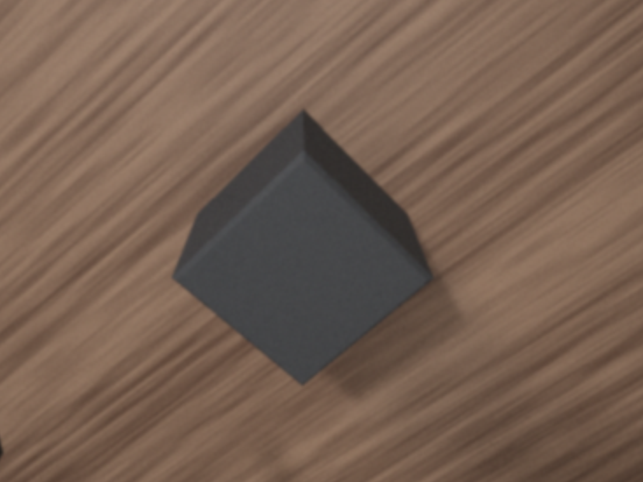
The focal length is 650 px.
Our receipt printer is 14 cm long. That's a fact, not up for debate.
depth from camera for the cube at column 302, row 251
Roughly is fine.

~14 cm.

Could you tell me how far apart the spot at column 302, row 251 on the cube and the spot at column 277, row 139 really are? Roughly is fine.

~4 cm.

